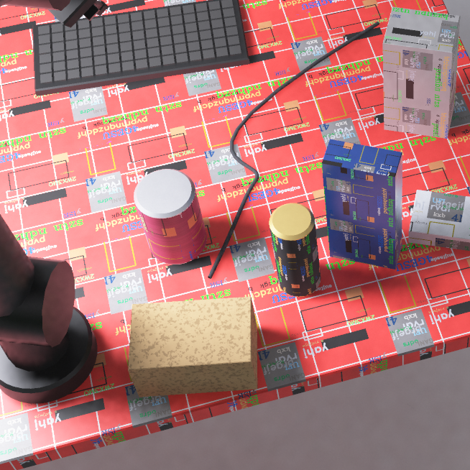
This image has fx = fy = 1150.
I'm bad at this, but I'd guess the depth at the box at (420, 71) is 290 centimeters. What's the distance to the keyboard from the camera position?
Approximately 164 centimeters.
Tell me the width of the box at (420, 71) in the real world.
The box at (420, 71): about 9 centimeters.
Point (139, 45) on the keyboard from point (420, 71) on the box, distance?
I'd say 44 centimeters.
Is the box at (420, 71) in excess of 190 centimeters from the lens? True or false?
False
